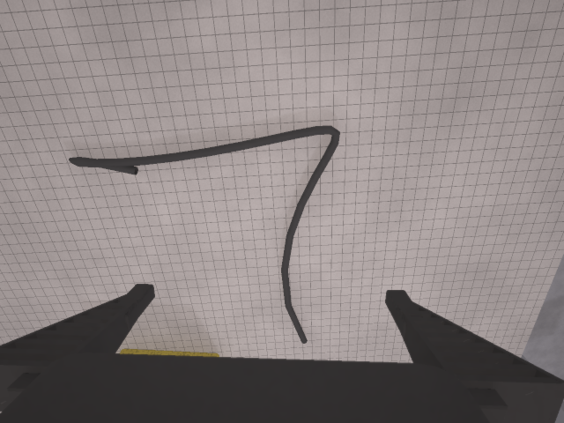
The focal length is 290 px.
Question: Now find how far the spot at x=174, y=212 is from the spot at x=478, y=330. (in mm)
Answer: 272

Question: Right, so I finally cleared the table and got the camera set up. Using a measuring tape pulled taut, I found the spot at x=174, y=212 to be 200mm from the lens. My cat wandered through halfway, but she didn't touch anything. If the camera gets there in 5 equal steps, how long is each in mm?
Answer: 40

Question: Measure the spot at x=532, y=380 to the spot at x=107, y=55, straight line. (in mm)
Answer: 223

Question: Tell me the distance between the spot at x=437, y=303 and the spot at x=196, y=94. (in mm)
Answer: 237

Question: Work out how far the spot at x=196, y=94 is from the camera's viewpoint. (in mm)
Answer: 169

